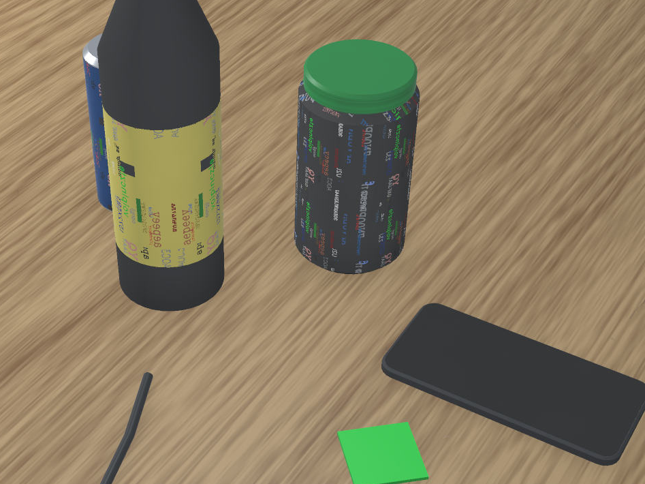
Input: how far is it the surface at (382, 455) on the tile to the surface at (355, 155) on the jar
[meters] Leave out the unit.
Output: 0.2
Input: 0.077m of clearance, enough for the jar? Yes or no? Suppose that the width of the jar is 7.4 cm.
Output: Yes.
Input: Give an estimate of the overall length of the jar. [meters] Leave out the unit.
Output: 0.153
